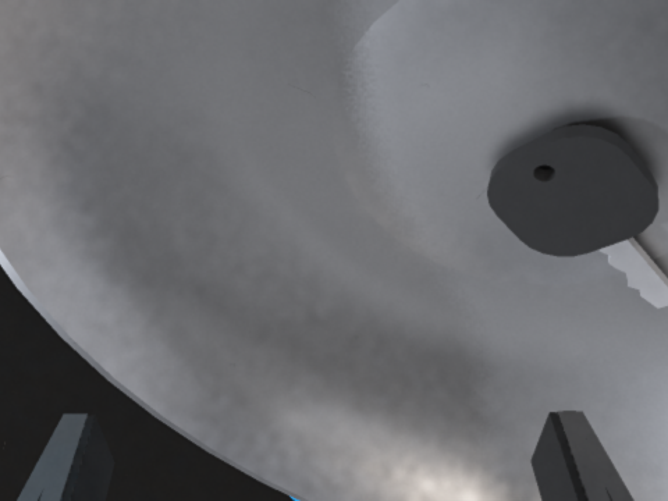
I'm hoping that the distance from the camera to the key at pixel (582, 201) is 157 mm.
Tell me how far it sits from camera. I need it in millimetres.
126 mm.

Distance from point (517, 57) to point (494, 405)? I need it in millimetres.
93 mm.

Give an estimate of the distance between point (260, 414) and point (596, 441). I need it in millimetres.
90 mm.

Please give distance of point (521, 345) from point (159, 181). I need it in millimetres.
97 mm.

